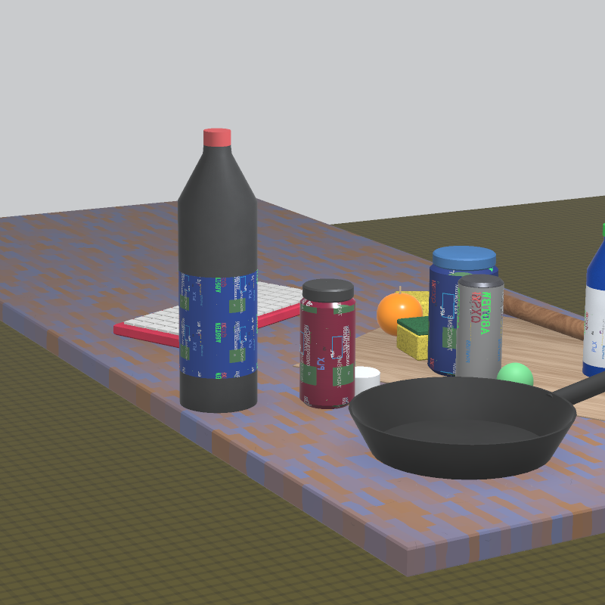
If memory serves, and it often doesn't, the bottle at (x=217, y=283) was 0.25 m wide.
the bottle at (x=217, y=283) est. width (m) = 0.09
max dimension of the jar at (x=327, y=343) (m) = 0.15
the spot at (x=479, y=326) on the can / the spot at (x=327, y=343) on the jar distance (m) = 0.18
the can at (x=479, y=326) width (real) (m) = 0.05
